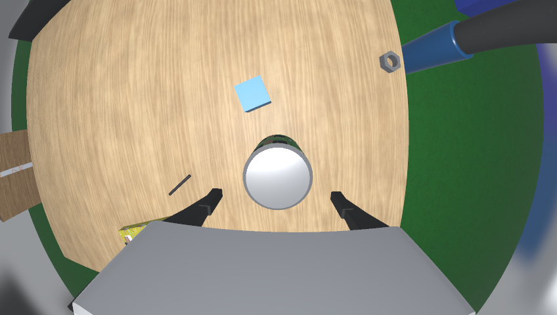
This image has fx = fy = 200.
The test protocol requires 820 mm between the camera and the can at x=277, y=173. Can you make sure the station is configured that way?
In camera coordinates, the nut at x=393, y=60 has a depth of 271 mm.
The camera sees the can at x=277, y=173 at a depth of 203 mm.
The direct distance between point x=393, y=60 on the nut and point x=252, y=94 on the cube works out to 243 mm.
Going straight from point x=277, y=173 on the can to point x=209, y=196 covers 83 mm.
